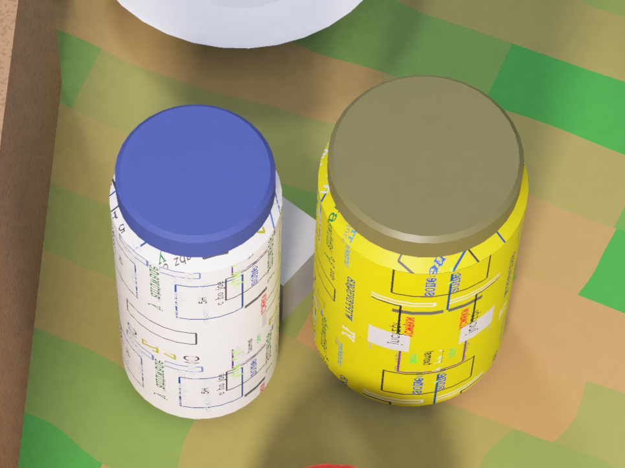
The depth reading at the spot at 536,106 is 1.227 metres.
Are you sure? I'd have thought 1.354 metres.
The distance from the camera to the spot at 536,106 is 1.227 metres.
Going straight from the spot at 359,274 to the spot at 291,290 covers 0.097 metres.
